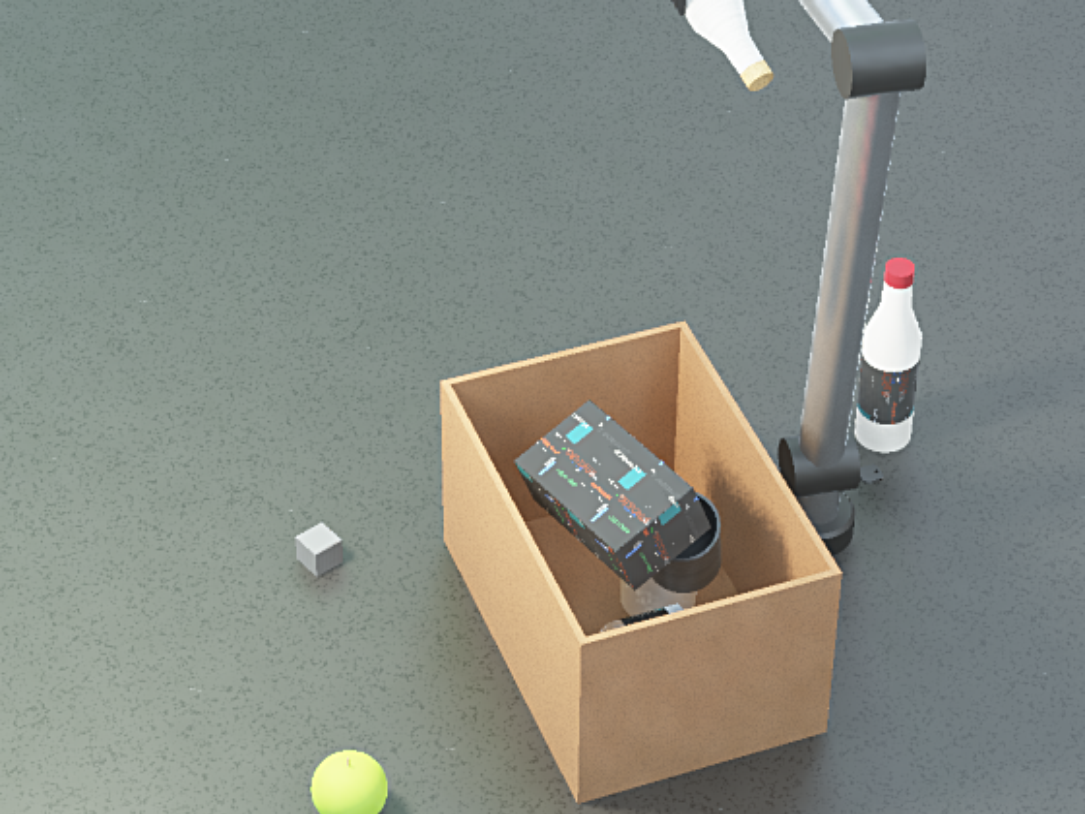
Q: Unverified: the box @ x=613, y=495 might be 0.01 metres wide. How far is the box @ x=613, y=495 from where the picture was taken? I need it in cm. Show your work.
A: Real size: about 10.8 cm
Edges: (574, 536), (649, 453)
Size in the image = sqrt((649 - 574)^2 + (536 - 453)^2) = 112 px
Focal length: about 3280 px
Depth = focal length * real size / size in the image = 3280 * 10.8 / 112 = 316.3 cm
